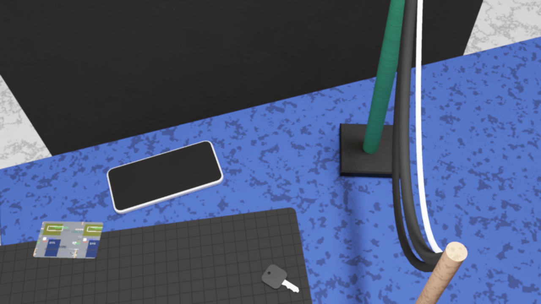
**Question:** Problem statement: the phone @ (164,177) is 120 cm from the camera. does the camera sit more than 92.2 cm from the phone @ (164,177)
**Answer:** Yes.

